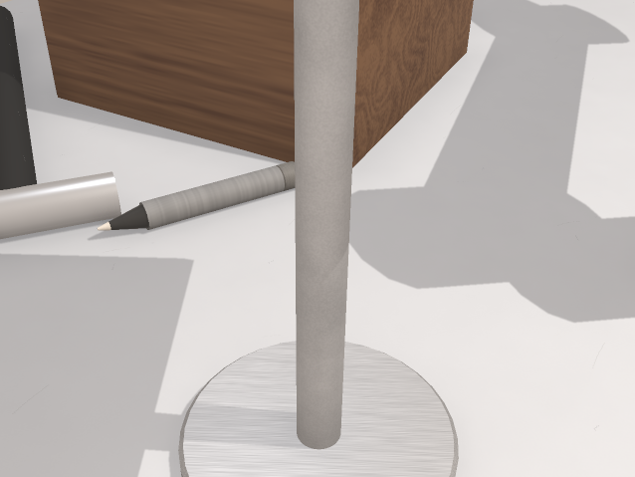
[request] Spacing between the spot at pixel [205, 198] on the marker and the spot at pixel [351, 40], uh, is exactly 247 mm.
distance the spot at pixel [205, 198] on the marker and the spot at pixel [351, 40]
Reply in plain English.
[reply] It's 247 mm, as stated.
